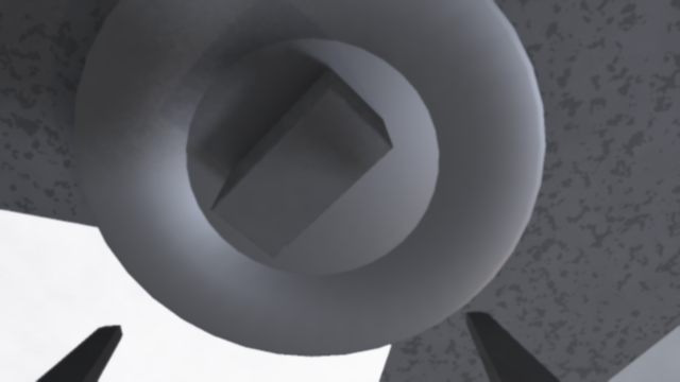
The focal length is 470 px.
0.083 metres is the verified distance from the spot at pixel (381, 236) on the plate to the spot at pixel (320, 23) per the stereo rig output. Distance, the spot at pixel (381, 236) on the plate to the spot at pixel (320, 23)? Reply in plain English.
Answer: Going straight from the spot at pixel (381, 236) on the plate to the spot at pixel (320, 23) covers 0.083 metres.
